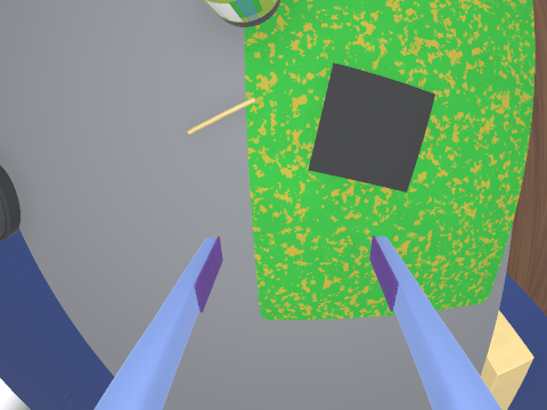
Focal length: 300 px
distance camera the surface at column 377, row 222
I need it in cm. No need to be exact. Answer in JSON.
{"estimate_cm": 22}

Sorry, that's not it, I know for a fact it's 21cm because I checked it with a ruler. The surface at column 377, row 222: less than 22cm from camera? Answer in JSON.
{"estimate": true}

